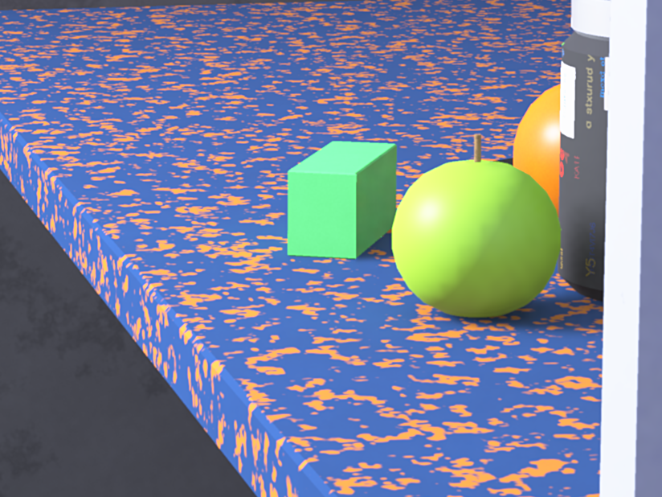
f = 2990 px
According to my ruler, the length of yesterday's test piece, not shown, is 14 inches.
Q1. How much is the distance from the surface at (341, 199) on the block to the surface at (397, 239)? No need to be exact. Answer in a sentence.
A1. The Euclidean distance from the surface at (341, 199) on the block to the surface at (397, 239) measures 4 inches.

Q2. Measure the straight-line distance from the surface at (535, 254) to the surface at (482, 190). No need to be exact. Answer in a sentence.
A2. The vector from the surface at (535, 254) to the surface at (482, 190) has a length of 1 inch.

